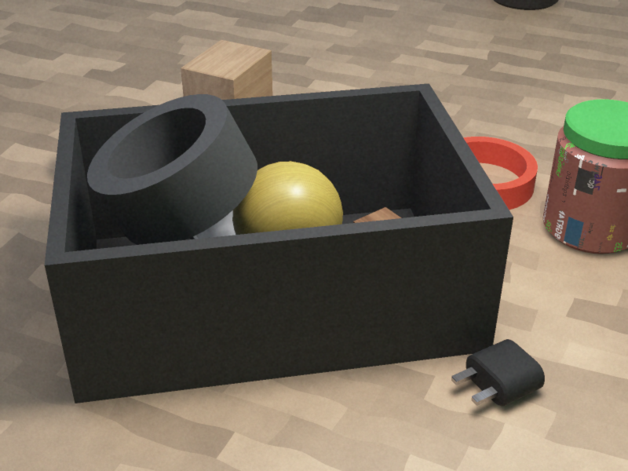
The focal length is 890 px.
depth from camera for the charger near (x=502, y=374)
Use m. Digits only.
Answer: 0.605
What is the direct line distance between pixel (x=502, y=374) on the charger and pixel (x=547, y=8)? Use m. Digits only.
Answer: 0.741
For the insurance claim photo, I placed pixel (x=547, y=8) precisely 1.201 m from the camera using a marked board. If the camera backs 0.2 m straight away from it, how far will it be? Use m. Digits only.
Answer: 1.401
